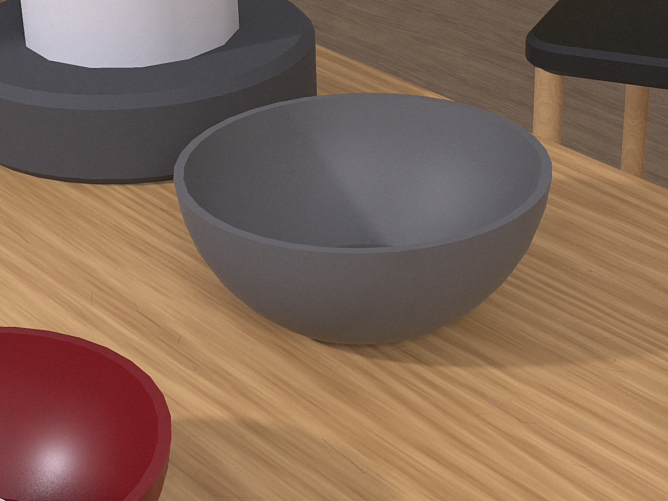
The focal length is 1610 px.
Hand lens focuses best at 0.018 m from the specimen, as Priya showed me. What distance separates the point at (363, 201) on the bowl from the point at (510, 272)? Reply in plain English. Straight-line distance, the point at (363, 201) on the bowl to the point at (510, 272): 0.078 m.
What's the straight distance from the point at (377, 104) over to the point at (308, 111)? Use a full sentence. A straight line from the point at (377, 104) to the point at (308, 111) would be 0.023 m long.
